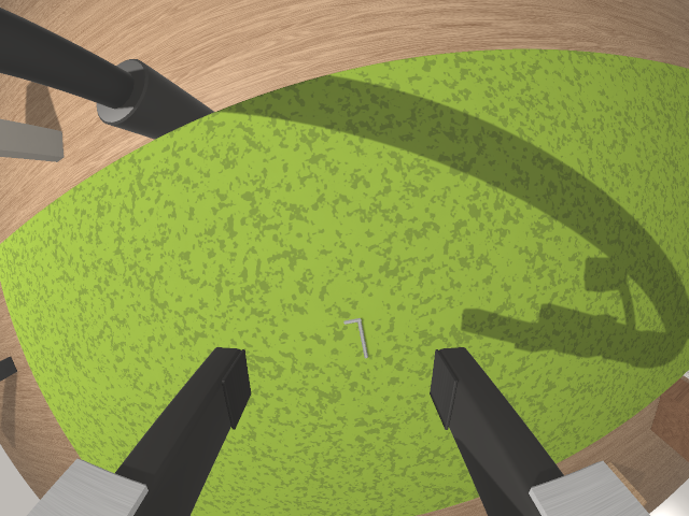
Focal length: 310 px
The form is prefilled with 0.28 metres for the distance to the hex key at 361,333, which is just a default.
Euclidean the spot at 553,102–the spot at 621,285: 0.28 metres
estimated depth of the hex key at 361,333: 0.33 metres
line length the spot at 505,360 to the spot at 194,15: 1.58 metres
